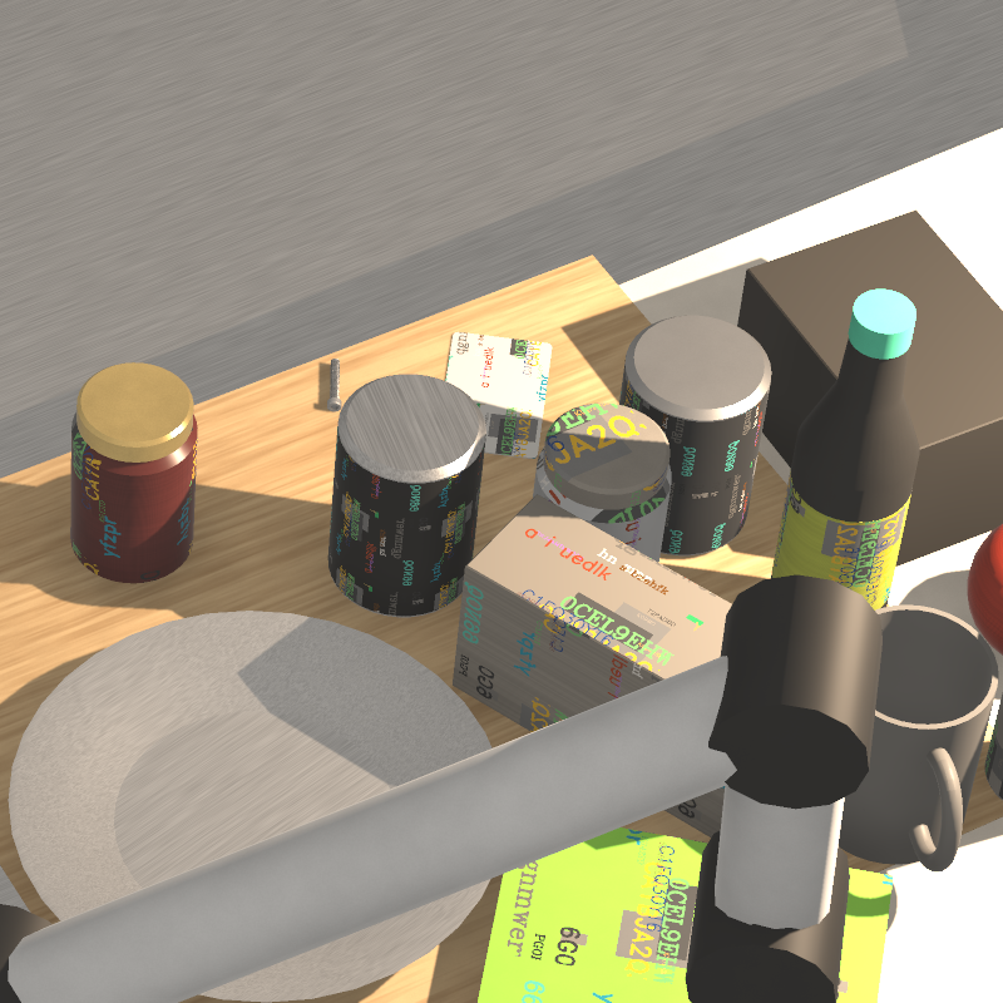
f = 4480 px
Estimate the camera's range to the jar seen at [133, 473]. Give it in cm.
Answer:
Roughly 223 cm from the viewpoint.
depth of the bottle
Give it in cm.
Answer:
Its depth is about 216 cm.
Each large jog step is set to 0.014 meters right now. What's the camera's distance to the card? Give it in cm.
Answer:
About 240 cm.
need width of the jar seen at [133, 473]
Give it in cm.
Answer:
Somewhere near 6 cm.
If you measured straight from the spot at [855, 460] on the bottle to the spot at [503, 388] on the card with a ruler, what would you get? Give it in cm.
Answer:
About 29 cm apart.
